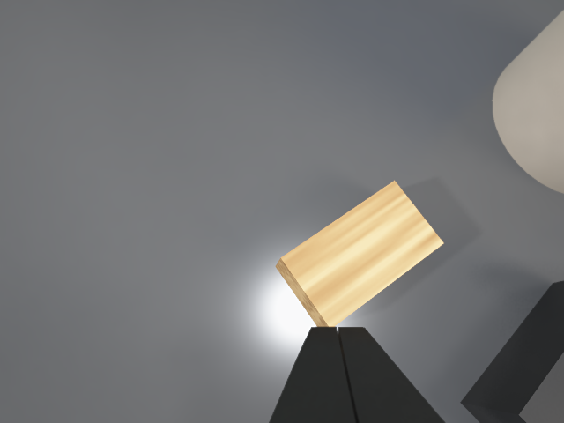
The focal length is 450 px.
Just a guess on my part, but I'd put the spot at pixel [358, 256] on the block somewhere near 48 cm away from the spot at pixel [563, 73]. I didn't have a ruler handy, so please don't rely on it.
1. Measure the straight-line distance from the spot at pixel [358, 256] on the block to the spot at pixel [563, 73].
approx. 10.8 cm
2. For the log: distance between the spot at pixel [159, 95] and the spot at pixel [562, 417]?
approx. 19.6 cm
